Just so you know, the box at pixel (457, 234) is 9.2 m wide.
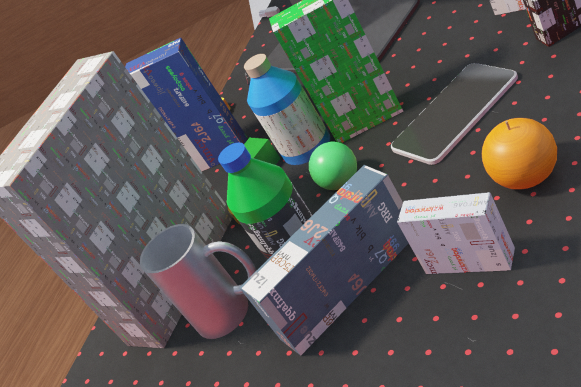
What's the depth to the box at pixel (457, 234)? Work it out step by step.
9.2 m can't be right, so I'll go by the picture.
Actual size ~ 9.2 cm
Endpoints: (407, 240), (506, 230)
Size in pixels = sqrt((506 - 407)**2 + (240 - 230)**2) = 100 px
Focal length ~ 800 px
Depth = focal length * actual size / size in pixels = 800 * 9.2 / 100 = 73.6 cm
